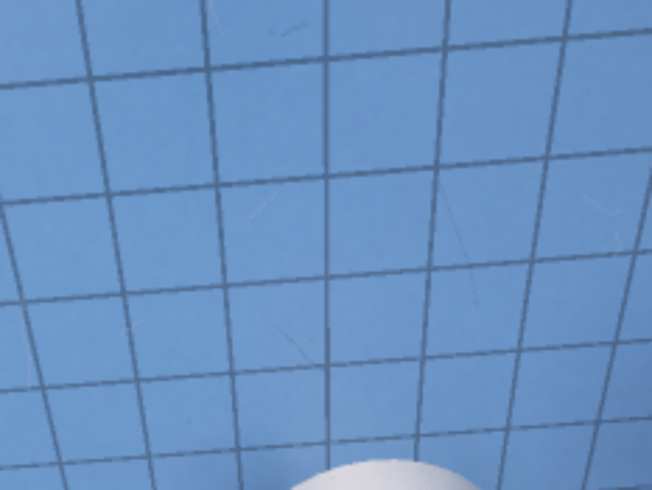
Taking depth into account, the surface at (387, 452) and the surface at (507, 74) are 3.5 in apart.
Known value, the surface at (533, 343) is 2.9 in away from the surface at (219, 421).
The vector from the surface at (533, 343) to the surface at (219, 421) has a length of 2.9 in.
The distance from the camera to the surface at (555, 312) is 6.4 in.
